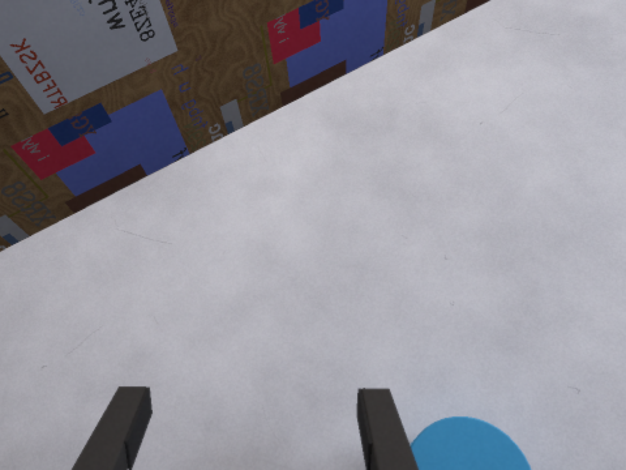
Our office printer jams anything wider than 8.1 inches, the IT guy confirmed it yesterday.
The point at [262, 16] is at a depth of 20.3 inches.
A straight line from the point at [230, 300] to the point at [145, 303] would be 1.3 inches long.
